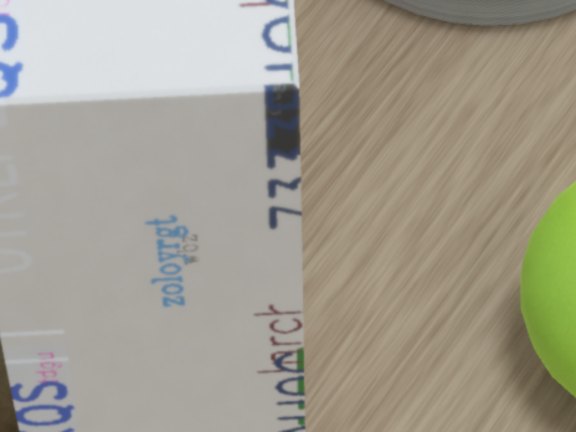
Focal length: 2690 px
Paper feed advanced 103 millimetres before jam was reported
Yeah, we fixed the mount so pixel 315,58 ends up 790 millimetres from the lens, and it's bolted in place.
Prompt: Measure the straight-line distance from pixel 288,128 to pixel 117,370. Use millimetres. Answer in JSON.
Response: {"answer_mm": 83}

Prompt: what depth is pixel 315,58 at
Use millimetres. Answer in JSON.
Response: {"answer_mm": 790}

